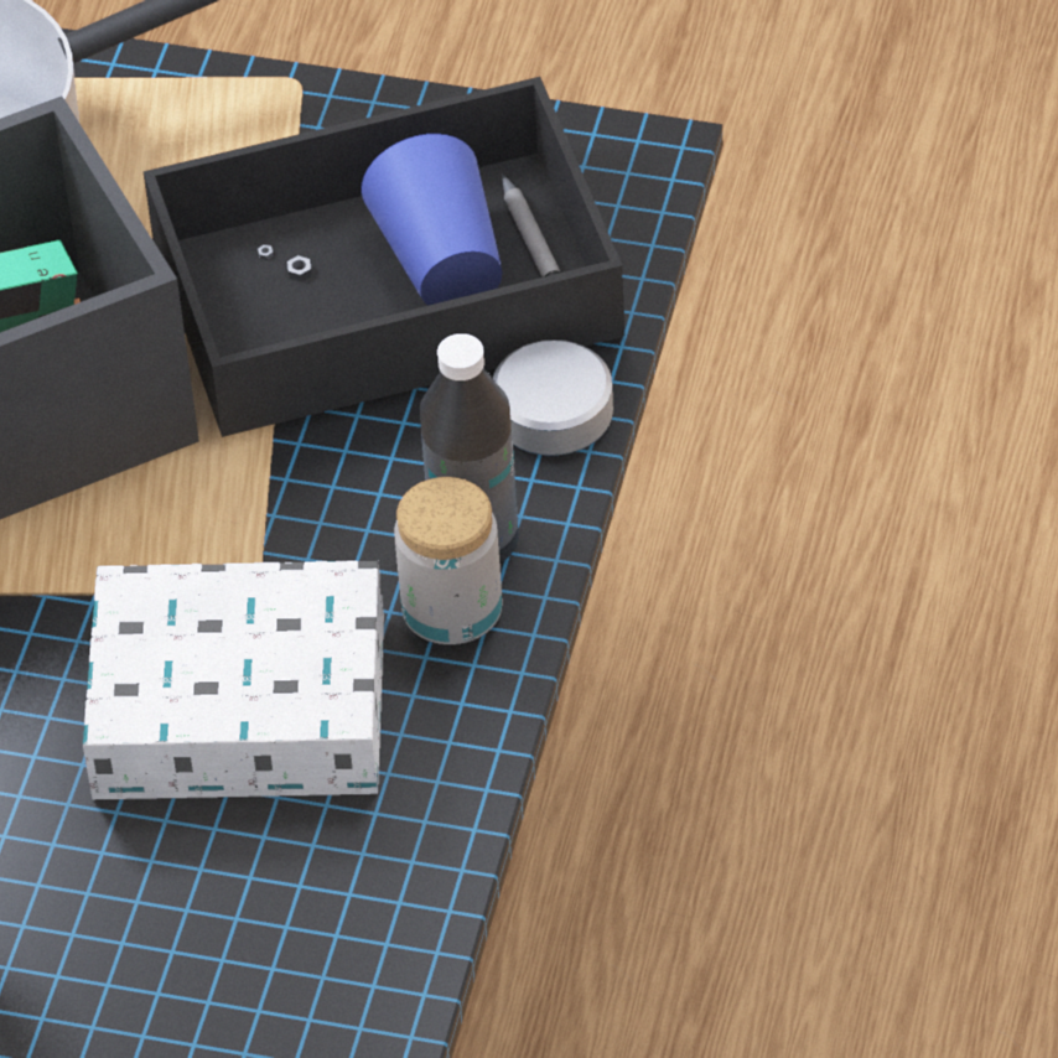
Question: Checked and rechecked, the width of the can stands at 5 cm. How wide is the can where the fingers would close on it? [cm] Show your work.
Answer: Actual size: about 5.0 cm, as given
Answer: 5.0 cm
